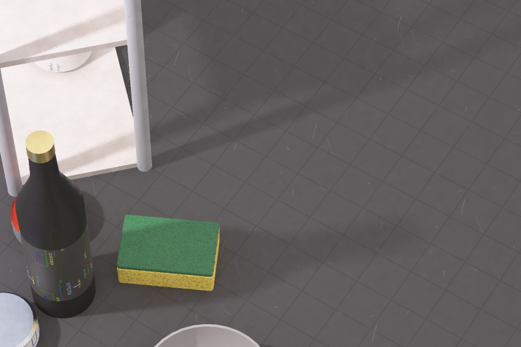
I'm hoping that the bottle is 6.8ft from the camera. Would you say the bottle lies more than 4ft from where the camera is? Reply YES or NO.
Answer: YES
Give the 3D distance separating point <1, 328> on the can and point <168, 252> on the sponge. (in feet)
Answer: 0.7ft
